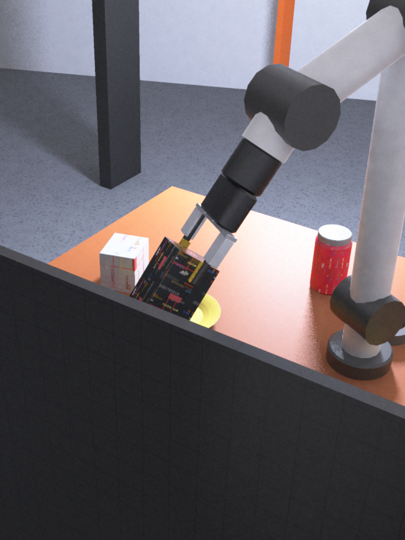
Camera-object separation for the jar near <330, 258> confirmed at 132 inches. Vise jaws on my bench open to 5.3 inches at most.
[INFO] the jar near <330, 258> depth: 132 inches
